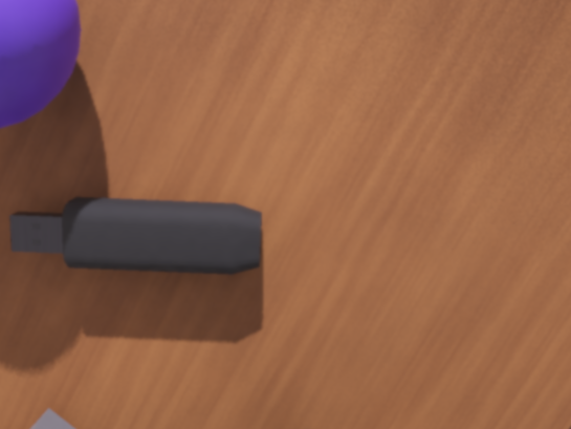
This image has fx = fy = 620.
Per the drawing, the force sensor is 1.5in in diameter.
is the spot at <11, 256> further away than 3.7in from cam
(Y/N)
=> Y
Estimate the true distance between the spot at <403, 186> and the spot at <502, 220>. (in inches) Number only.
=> 0.9
